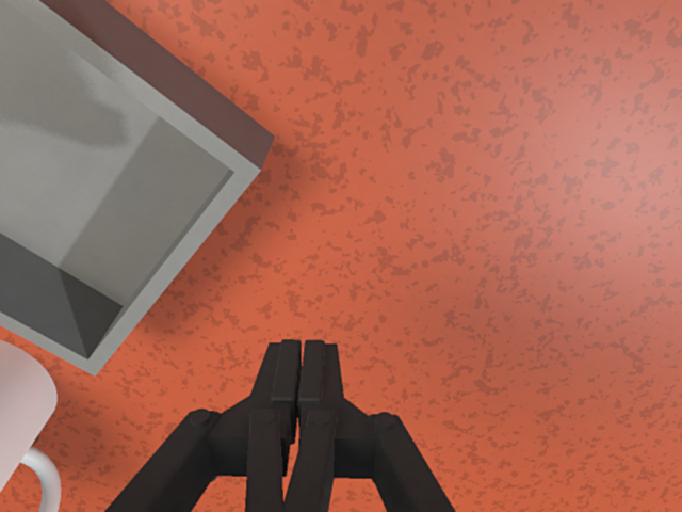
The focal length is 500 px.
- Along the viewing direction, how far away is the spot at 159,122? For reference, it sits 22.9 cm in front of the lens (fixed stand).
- 22.9 cm
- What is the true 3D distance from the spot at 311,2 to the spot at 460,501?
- roughly 33.7 cm
